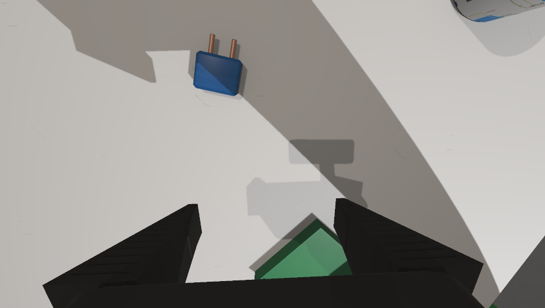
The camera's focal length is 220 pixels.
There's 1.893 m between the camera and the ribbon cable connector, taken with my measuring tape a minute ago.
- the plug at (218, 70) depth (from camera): 0.19 m
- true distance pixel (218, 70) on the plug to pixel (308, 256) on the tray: 0.241 m
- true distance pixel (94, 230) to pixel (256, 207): 0.191 m
